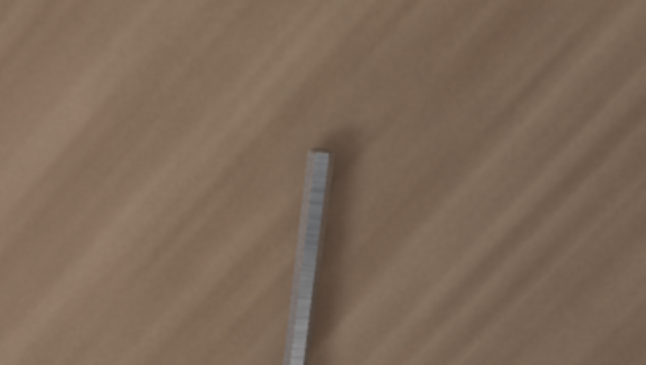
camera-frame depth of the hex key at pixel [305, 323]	14.8 centimeters.
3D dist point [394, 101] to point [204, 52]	2.5 centimeters.
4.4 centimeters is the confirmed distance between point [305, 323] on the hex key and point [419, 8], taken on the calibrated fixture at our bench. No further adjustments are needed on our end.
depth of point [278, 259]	14.8 centimeters.
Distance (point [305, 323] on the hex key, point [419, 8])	4.4 centimeters.
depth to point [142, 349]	15 centimeters.
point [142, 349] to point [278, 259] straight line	2.3 centimeters.
